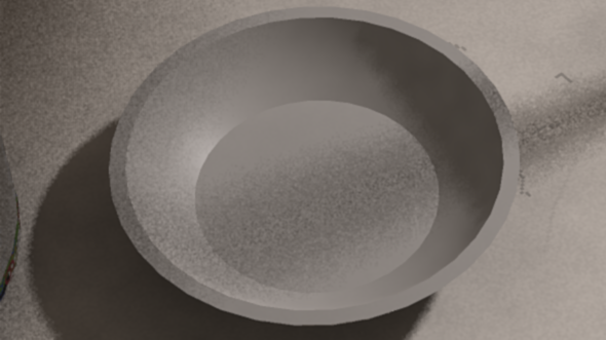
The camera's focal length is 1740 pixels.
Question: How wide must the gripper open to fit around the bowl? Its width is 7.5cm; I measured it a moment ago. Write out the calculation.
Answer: Physical span ≈ 7.5 cm (your figure)
So the width is 7.5 cm.
